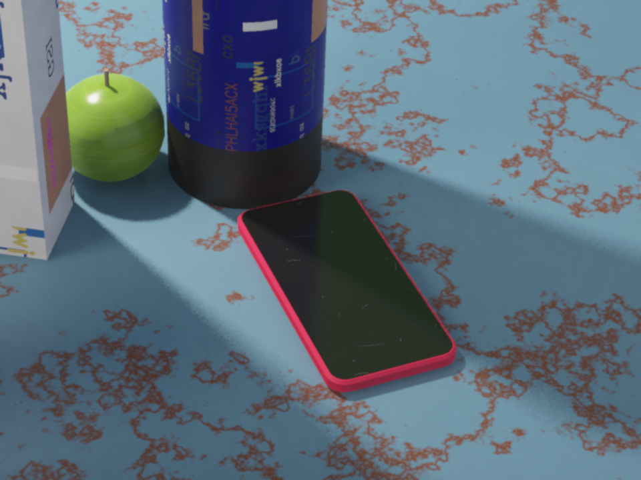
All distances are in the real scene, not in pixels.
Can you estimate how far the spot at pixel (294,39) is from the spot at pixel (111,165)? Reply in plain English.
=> Straight line: 127 mm.
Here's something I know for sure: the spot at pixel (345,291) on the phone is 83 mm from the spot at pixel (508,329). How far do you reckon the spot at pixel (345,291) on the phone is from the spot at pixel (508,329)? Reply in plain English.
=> It comes to 83 mm.
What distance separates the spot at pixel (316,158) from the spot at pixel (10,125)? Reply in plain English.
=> It comes to 179 mm.
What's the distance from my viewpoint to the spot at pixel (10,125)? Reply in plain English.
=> 783 mm from the camera.
